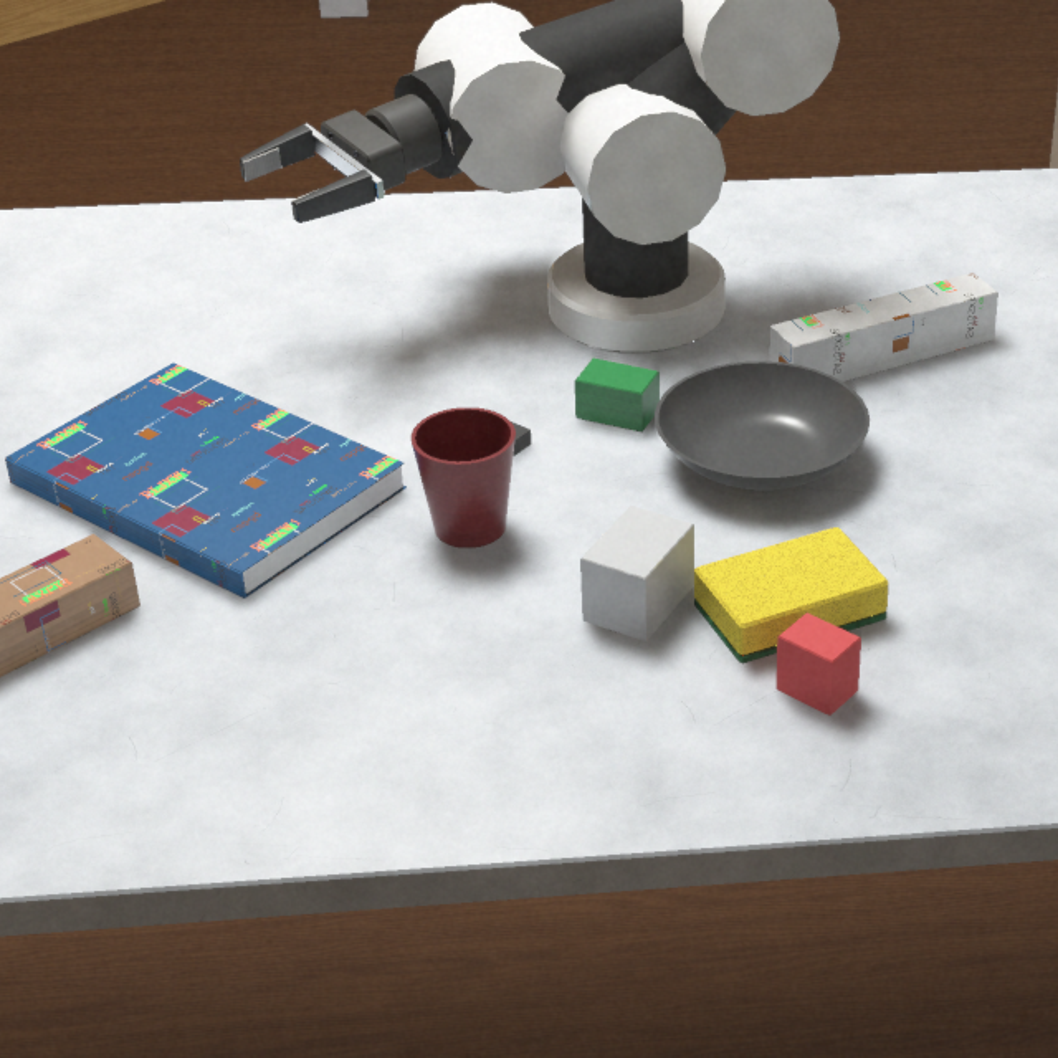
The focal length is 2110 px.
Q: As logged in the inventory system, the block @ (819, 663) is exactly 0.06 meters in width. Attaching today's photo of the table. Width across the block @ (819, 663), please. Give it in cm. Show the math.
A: Real size ≈ 6.0 cm (as stated)
Answer: 6.0 cm
